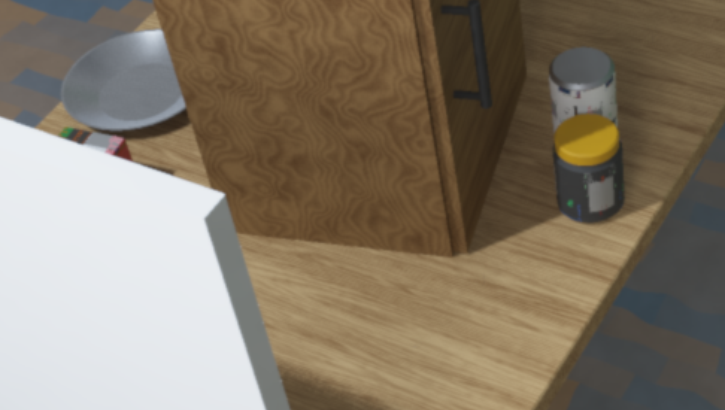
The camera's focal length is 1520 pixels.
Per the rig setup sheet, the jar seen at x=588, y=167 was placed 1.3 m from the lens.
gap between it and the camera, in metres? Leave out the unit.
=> 1.3
